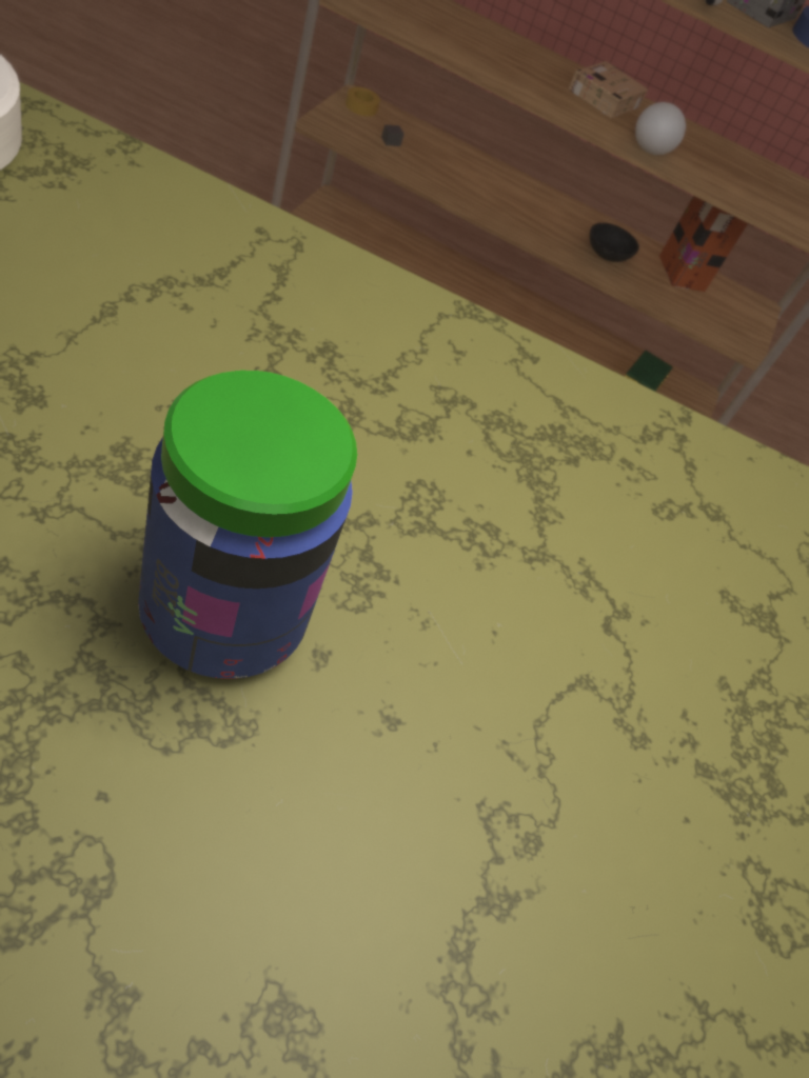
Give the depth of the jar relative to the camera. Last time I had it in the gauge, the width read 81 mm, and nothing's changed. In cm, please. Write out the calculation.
True size = 8.1 cm (from the question)
Edges: (146, 512), (338, 537)
Size in the image = √((338 - 146)² + (537 - 512)²) = 194 px
Focal length ≈ 950 px
Depth = focal length × true size / size in the image = 950 × 8.1 / 194 = 39.7 cm
